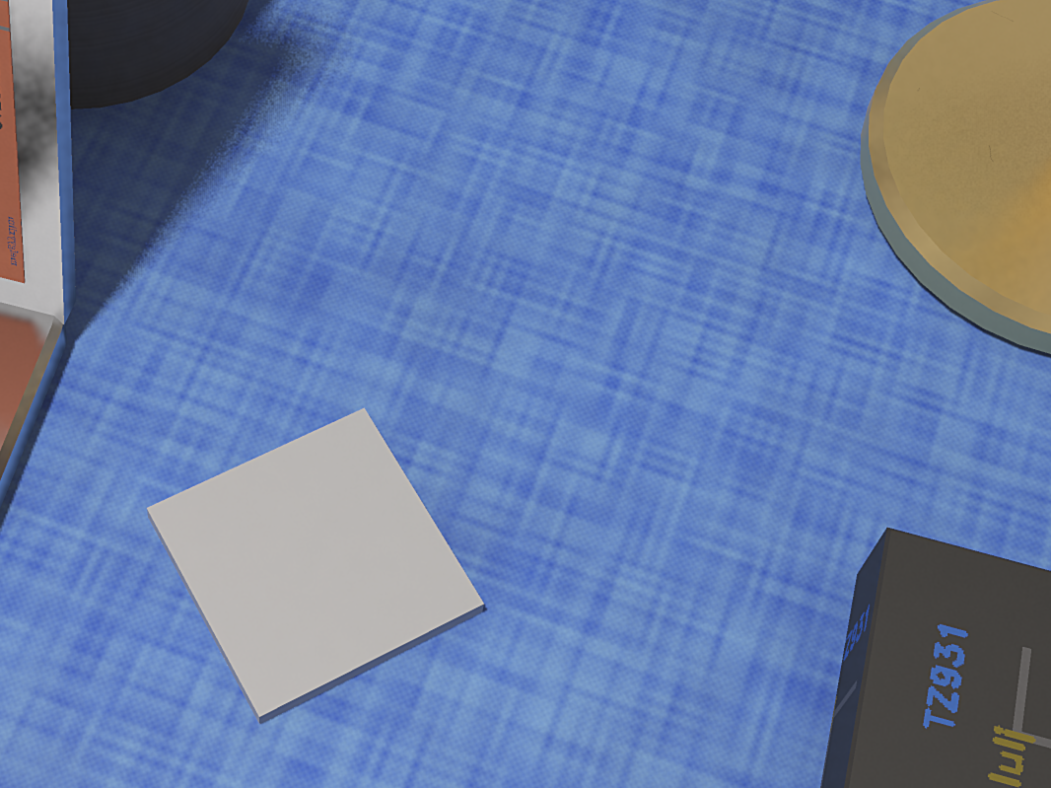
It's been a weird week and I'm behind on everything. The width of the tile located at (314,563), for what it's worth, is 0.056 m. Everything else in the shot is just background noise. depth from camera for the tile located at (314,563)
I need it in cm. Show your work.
True size = 5.6 cm (as stated)
Edge pixels: (201, 617), (423, 504)
Size in the image = sqrt((423 - 201)^2 + (617 - 504)^2) = 249 px
Focal length: about 1920 px
Depth = focal length * true size / size in the image = 1920 * 5.6 / 249 = 43.2 cm
